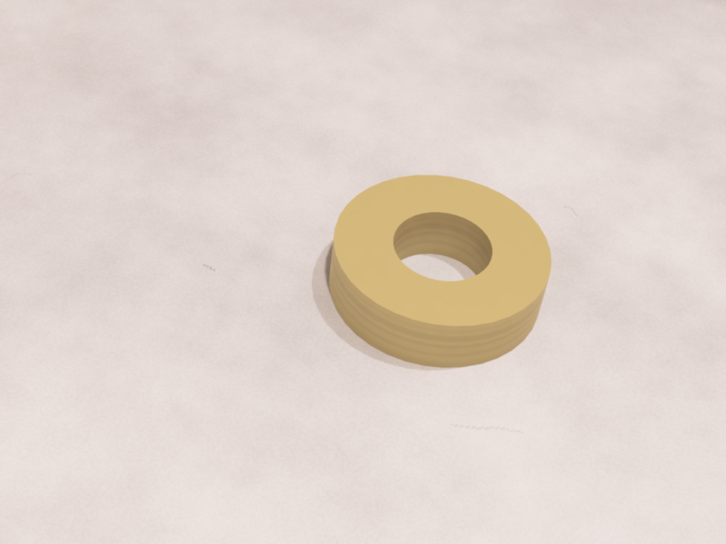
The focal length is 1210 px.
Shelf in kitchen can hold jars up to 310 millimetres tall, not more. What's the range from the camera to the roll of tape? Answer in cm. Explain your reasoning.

Physical size ≈ 6.8 cm
Endpoints: (331, 259), (547, 283)
Size in the image = √((547 − 331)² + (283 − 259)²) = 217 px
Distance from the camera = focal length × physical size ÷ size in the image = 1210 × 6.8 ÷ 217 = 37.9 cm
